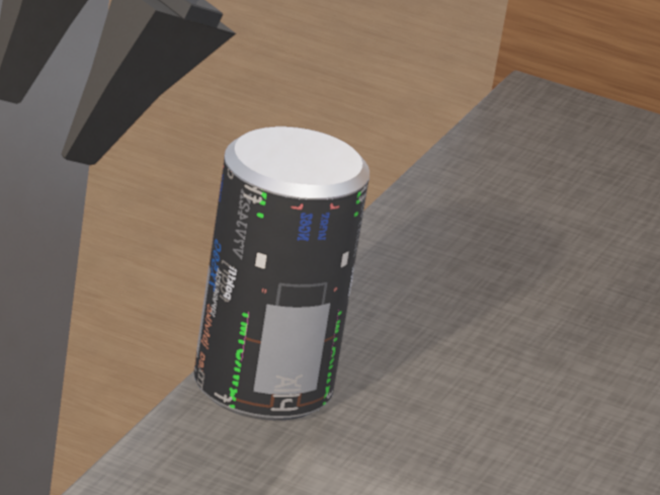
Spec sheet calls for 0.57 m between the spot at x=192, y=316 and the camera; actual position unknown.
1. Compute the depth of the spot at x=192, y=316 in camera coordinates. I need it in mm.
3281 mm
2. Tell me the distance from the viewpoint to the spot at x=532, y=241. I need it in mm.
1639 mm
